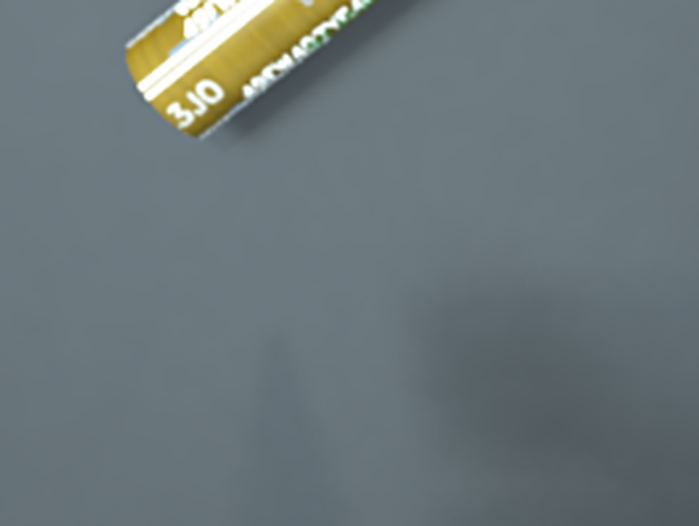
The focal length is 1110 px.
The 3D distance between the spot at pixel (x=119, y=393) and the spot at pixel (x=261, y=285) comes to 3.3 cm.
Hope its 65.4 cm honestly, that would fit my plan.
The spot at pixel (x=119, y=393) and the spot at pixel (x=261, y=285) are 3.3 cm apart.
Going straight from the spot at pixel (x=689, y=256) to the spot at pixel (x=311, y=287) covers 6.2 cm.
